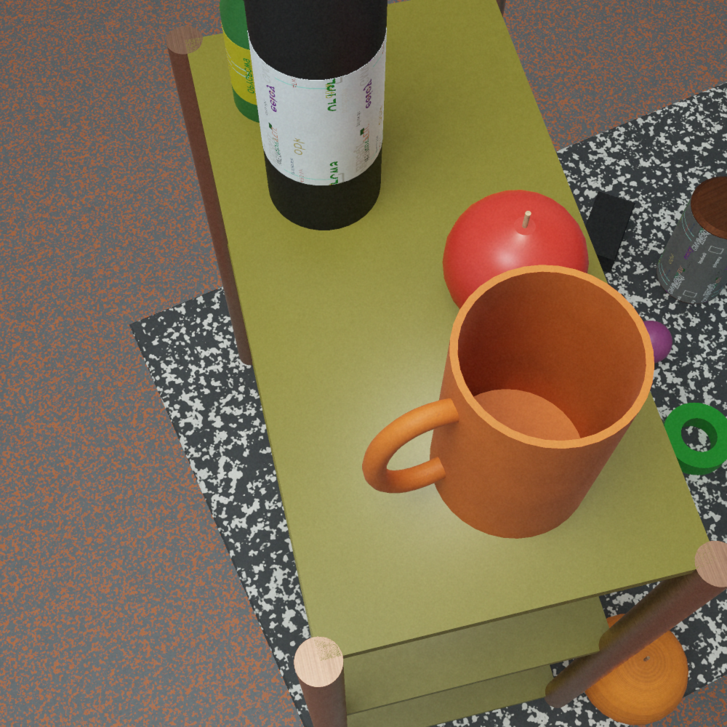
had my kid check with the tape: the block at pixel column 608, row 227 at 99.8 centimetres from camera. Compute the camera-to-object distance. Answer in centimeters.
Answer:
99.8 centimetres
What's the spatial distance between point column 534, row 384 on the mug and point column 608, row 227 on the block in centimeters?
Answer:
55.6 centimetres
